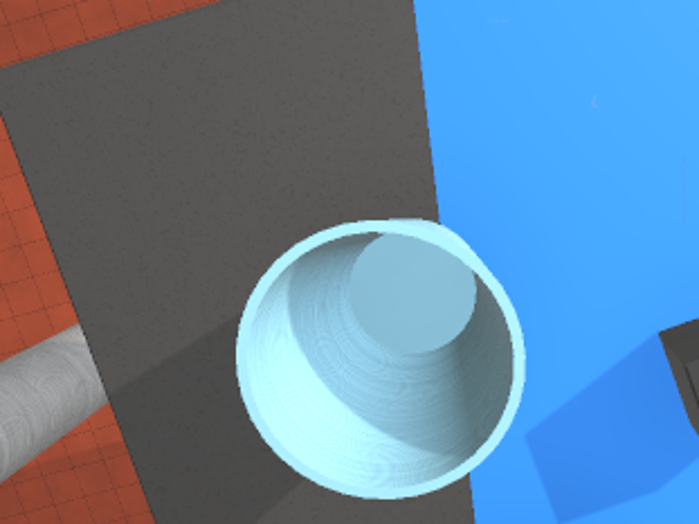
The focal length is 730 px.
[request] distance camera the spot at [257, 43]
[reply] 0.275 m
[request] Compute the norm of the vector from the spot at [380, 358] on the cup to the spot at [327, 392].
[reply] 0.04 m
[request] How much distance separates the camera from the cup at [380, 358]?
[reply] 0.274 m
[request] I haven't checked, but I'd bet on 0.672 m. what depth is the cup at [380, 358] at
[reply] 0.274 m
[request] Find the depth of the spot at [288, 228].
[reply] 0.286 m
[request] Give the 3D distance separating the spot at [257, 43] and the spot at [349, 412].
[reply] 0.137 m
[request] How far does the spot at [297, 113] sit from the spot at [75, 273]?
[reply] 0.107 m
